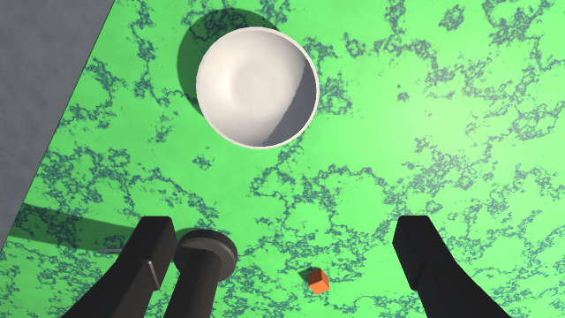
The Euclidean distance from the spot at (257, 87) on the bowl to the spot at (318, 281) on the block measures 290 mm.
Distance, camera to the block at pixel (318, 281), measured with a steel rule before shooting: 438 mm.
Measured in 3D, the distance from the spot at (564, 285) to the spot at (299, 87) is 522 mm.
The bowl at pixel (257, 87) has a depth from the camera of 326 mm.
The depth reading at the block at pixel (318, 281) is 438 mm.
